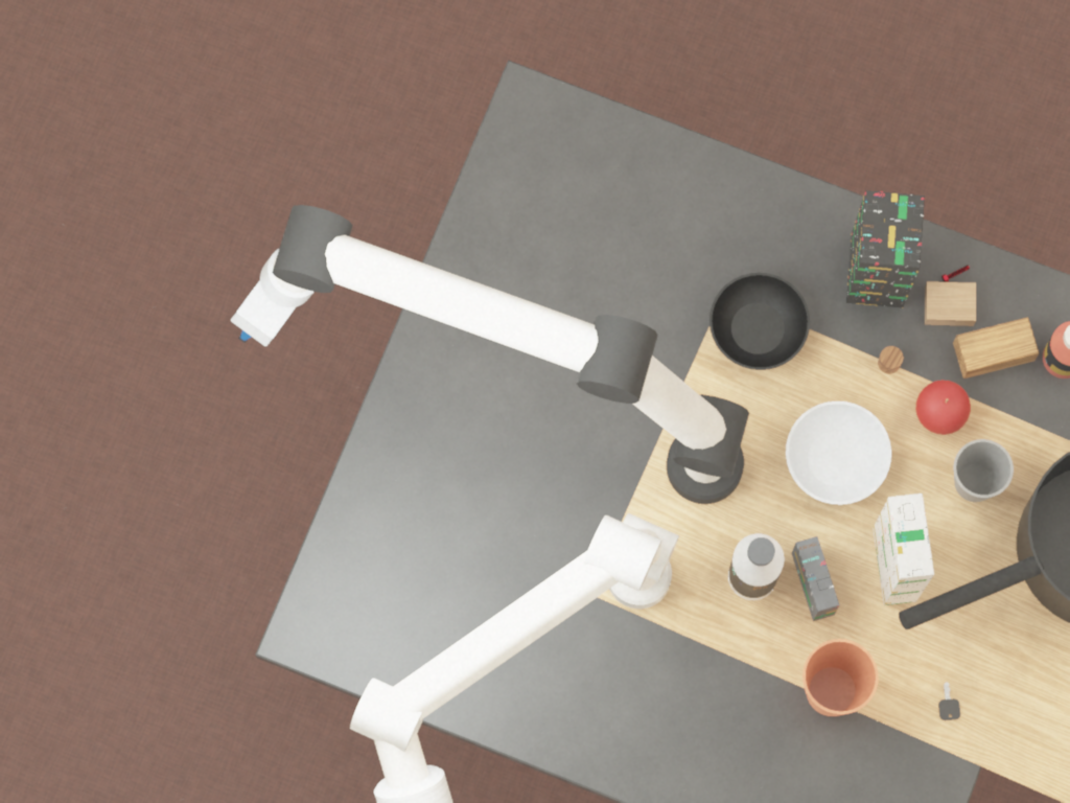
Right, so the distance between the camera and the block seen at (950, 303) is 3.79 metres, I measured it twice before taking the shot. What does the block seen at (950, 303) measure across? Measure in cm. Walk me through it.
Distance = 379.0 cm, as given
Endpoints: (924, 303), (974, 304)
Span in pixels = √((974 - 924)² + (304 - 303)²) = 50 px
Focal length ≈ 3290 px
True span = distance · span in pixels / focal length = 379.0 · 50 / 3290 = 5.8 cm
